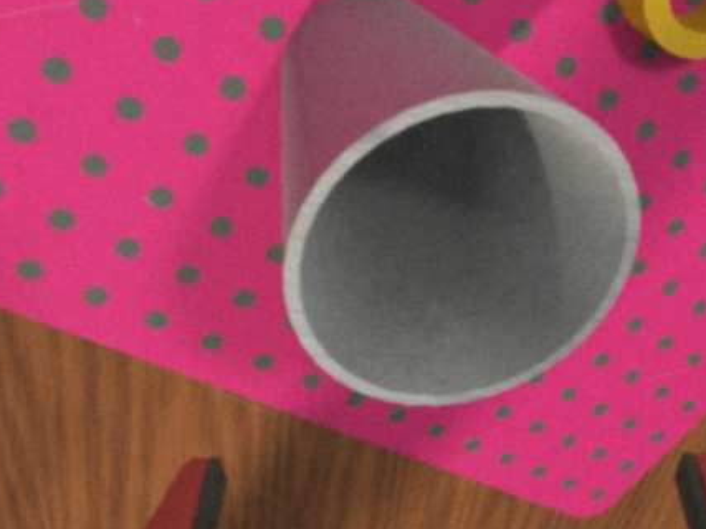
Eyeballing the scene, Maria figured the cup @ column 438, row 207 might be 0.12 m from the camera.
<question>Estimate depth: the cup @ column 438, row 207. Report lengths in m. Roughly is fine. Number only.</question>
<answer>0.24</answer>
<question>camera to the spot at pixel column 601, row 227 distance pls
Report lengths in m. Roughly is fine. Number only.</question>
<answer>0.18</answer>
